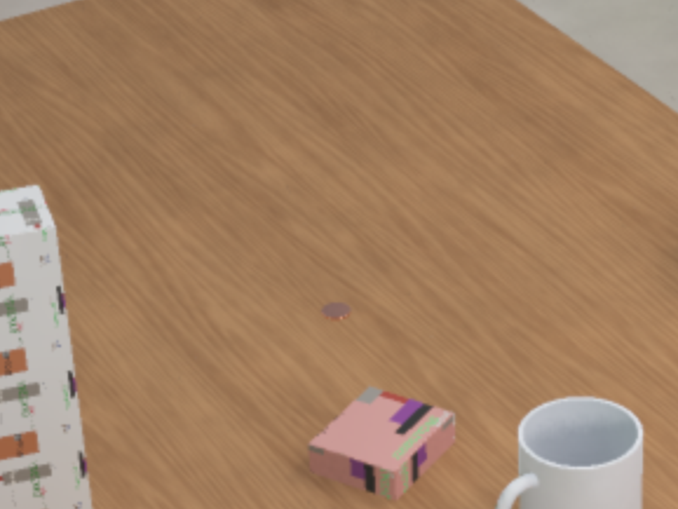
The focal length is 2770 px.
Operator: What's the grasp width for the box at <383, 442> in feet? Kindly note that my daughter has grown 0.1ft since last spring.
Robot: 0.3ft
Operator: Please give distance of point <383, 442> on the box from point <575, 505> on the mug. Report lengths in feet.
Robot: 0.7ft
